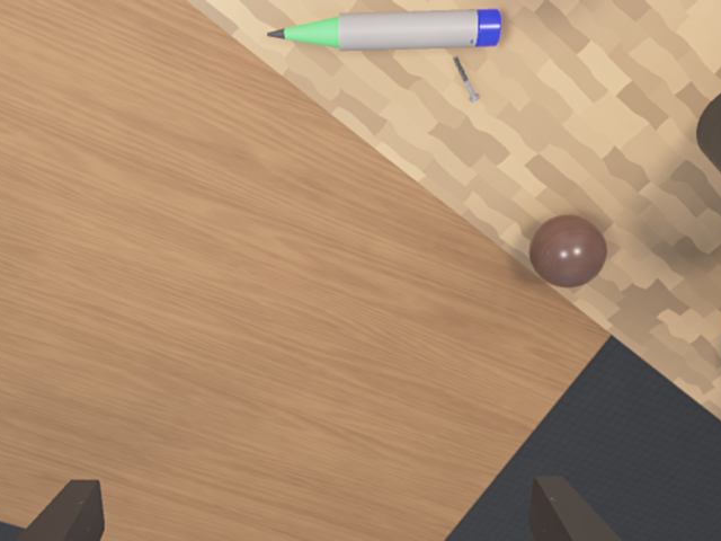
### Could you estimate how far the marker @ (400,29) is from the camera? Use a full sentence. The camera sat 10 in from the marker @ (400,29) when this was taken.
The range from the camera to the marker @ (400,29) is 10 in.

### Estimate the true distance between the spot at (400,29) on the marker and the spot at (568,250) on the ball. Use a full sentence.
A straight line from the spot at (400,29) on the marker to the spot at (568,250) on the ball would be 4.4 in long.

